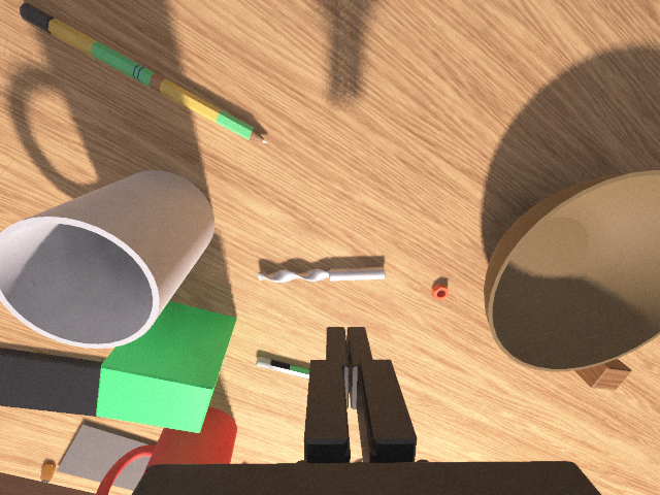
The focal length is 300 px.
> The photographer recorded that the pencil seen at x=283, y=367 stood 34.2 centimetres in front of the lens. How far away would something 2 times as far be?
Going by the figure you gave, it's 68.4 centimetres.
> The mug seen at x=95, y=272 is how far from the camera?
That's 22.4 centimetres.
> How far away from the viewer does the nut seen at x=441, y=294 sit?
32 centimetres from the camera.
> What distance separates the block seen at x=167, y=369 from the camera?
23.8 centimetres.
